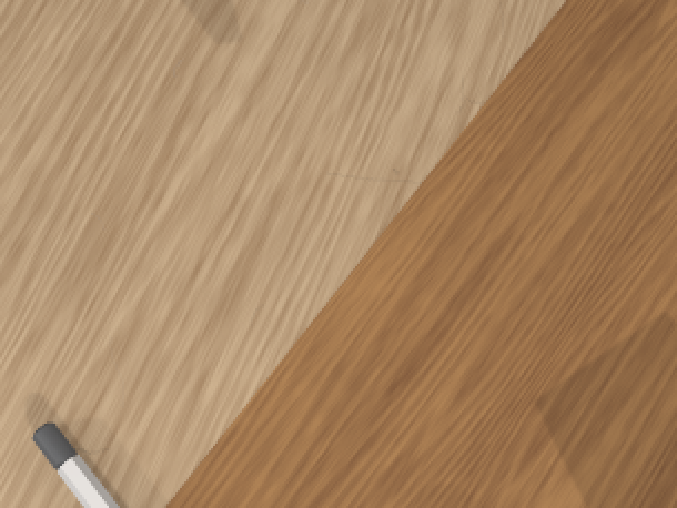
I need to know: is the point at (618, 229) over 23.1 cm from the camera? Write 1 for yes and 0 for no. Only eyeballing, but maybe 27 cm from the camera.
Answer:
1
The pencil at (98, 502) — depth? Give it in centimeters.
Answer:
25.3
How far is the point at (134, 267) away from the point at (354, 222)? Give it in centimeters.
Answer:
7.1
